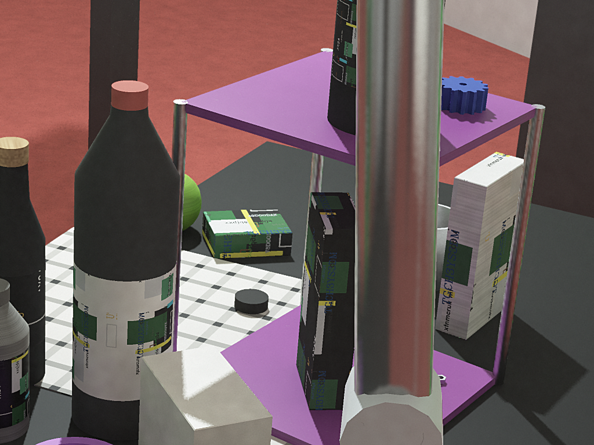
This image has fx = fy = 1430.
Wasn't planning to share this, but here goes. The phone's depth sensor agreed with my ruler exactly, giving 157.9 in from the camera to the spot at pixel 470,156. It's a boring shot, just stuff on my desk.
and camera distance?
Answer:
157.9 in
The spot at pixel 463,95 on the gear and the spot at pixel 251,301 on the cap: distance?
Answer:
14.5 in
